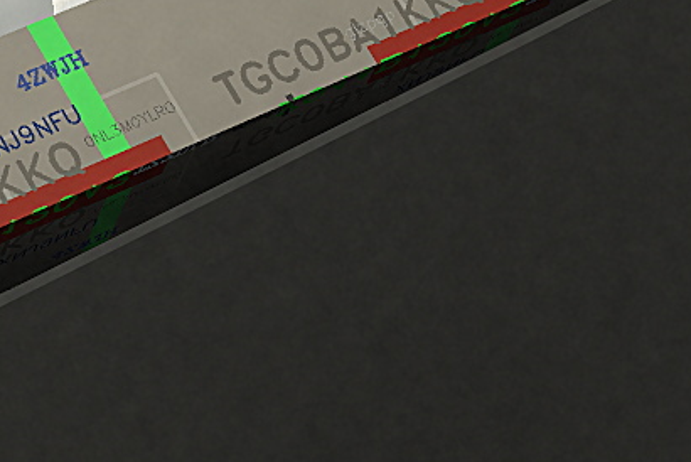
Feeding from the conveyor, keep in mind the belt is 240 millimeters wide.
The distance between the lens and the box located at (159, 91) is 657 millimeters.
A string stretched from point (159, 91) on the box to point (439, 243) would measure 64 millimeters.
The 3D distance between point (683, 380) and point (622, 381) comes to 16 millimeters.
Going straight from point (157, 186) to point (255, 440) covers 57 millimeters.
